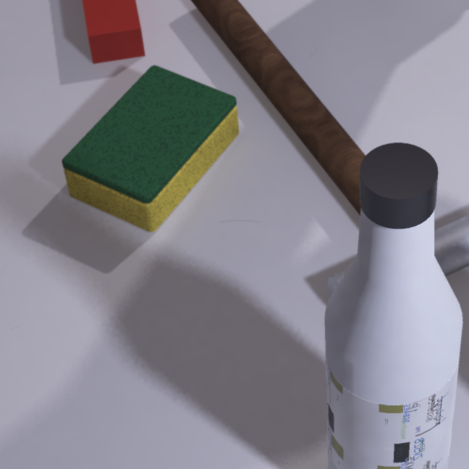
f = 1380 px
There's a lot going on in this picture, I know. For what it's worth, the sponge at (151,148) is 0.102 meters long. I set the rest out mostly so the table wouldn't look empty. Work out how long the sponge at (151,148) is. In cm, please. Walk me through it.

Real size = 10.2 cm (your figure)
Answer: 10.2 cm
